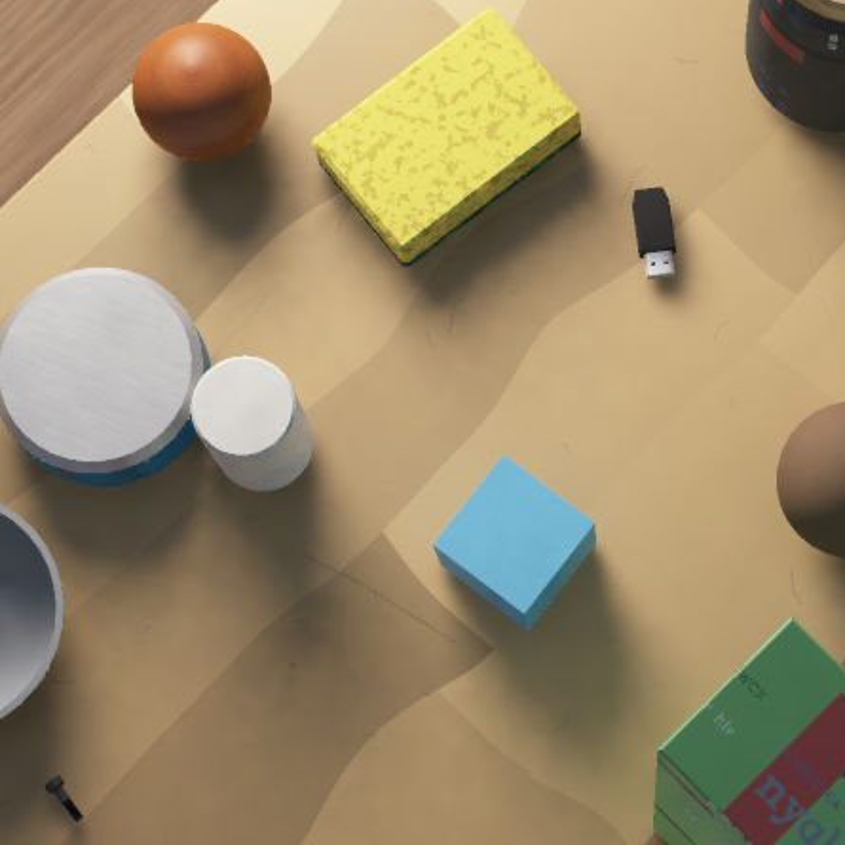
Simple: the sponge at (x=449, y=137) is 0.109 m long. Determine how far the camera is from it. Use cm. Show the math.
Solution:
Actual size ~ 10.9 cm (from the question)
Opposite edges: (355, 207), (540, 65)
Apparent size = sqrt((540 - 355)**2 + (207 - 65)**2) = 233 px
Focal length ~ 2950 px
Depth = focal length * actual size / apparent size = 2950 * 10.9 / 233 = 138.0 cm
